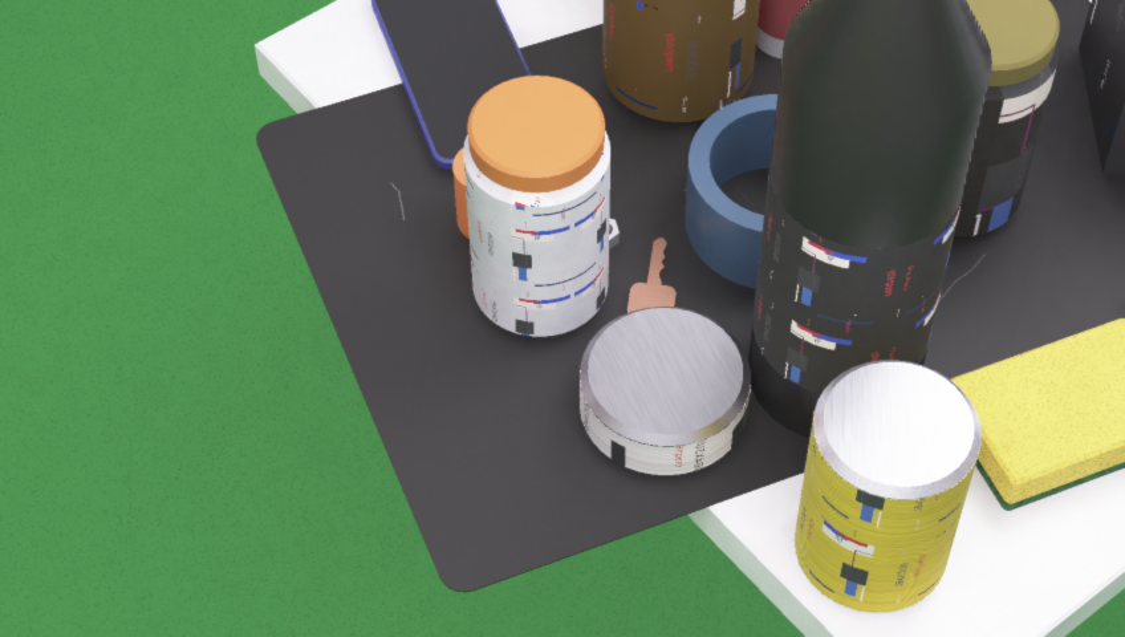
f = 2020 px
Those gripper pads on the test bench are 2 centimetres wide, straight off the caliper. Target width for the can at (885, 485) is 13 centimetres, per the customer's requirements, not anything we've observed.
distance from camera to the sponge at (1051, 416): 99 centimetres
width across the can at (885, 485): 7 centimetres
